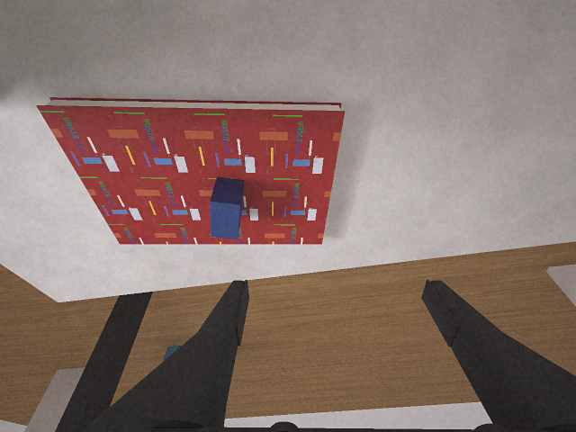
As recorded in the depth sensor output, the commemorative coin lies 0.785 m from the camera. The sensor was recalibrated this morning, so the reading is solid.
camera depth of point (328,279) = 1.562 m.
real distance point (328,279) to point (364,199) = 1.342 m.
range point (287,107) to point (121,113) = 0.121 m.
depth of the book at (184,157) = 0.226 m.
